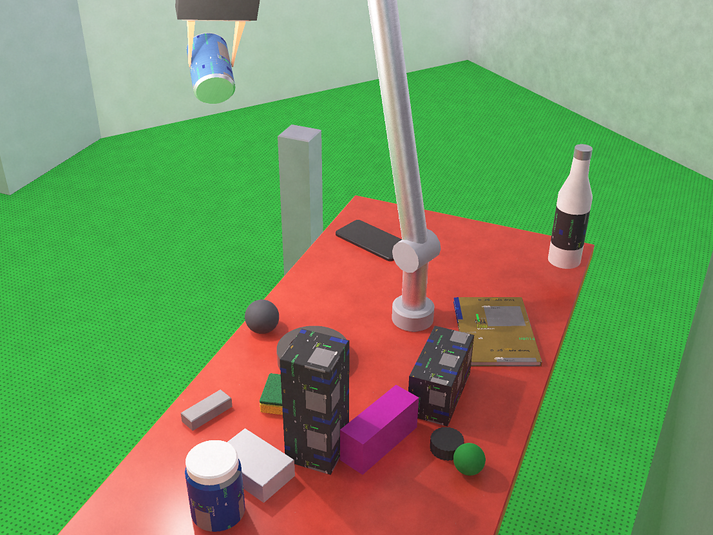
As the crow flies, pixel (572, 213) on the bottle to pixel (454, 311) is 27.9 cm.
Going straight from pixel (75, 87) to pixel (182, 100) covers 56.2 cm.
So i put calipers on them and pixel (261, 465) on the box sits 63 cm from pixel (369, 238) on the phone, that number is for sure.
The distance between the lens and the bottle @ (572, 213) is 148.8 cm.
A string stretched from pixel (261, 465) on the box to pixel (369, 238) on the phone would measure 63 cm.
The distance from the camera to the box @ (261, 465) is 109.6 cm.
